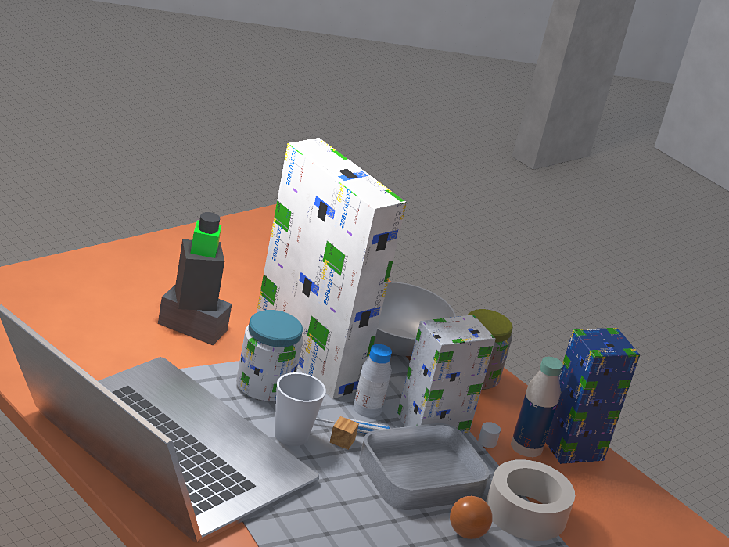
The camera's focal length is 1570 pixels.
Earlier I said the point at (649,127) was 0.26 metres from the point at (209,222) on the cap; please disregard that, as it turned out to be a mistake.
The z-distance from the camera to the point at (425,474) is 2.17 metres.
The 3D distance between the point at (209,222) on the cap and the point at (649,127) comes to 3.15 metres.
